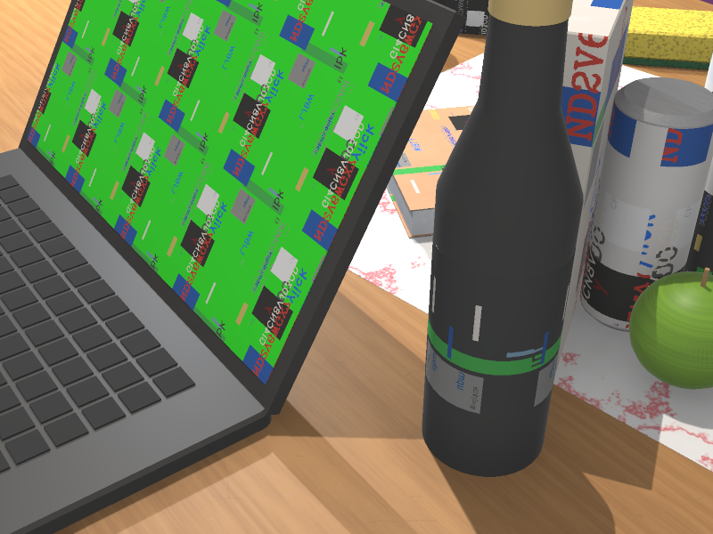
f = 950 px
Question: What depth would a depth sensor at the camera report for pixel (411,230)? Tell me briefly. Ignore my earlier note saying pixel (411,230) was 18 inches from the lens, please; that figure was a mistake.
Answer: It's about 24 inches away.

